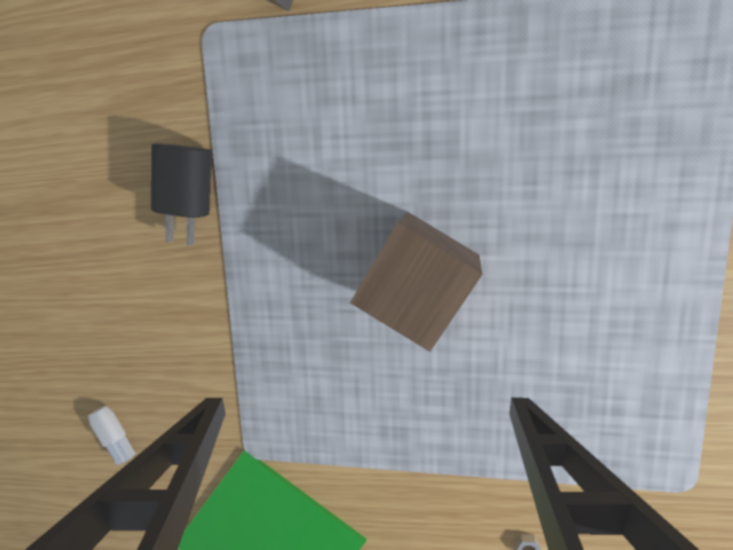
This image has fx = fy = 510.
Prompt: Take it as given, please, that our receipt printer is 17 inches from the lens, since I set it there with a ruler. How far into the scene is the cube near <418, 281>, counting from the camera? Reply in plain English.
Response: The camera depth at the cube near <418, 281> is 9.2 inches.

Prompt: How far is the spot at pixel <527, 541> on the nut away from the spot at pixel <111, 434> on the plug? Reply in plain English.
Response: Measured in 3D, the distance from the spot at pixel <527, 541> on the nut to the spot at pixel <111, 434> on the plug is 10.5 inches.

